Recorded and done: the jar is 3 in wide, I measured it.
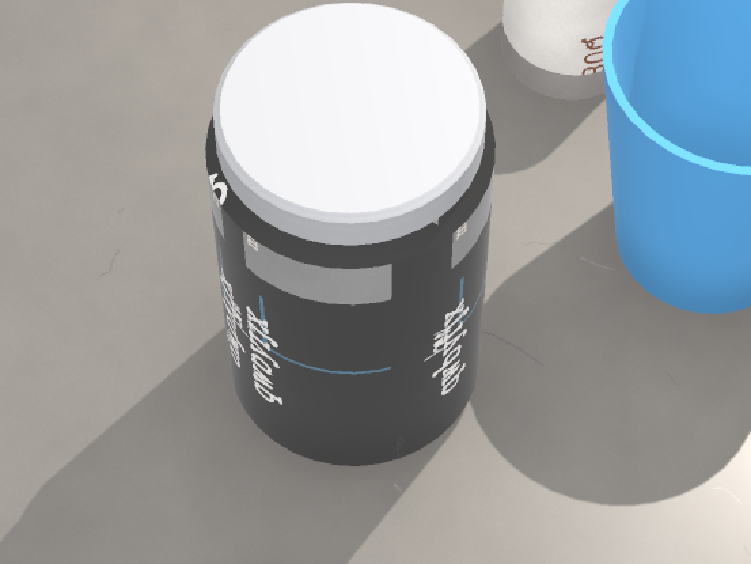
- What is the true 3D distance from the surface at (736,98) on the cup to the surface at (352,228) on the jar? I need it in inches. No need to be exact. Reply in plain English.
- Straight line: 8 in.
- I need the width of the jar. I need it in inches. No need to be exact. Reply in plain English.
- No need to estimate: it's 3 in.
